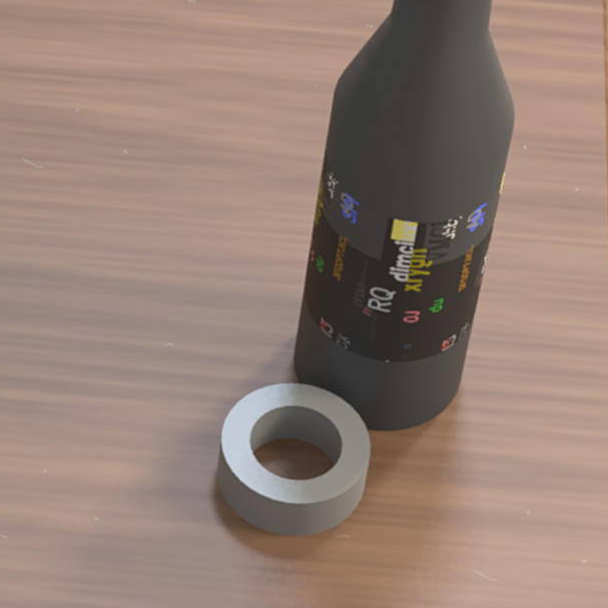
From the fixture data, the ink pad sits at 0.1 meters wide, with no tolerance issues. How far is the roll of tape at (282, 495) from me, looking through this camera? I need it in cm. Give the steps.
Actual size ~ 5.1 cm
Edges: (219, 449), (367, 470)
Size in pixels = sqrt((367 - 219)**2 + (470 - 449)**2) = 149 px
Focal length ~ 3930 px
Depth = focal length * actual size / size in pixels = 3930 * 5.1 / 149 = 134.5 cm
